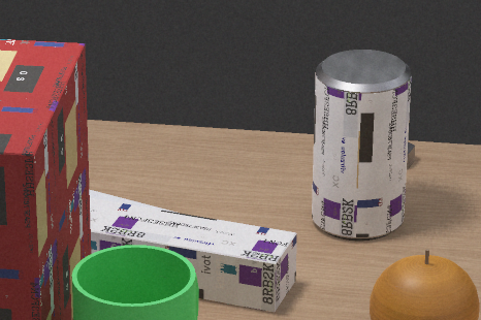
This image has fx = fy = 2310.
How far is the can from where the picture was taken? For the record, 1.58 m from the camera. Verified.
1.58 m
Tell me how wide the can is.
around 0.06 m
